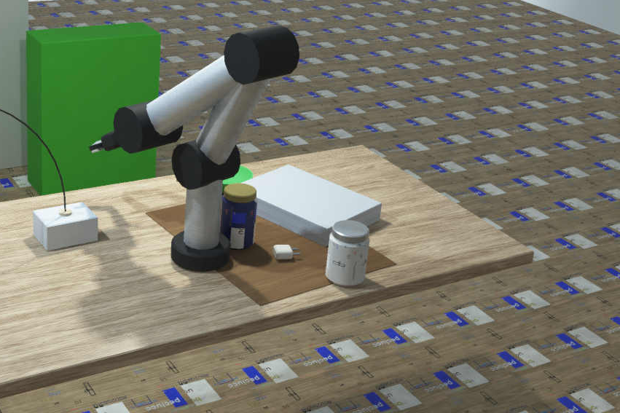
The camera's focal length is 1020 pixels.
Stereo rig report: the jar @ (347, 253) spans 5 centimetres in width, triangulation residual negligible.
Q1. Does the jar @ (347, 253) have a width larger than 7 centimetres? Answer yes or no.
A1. no

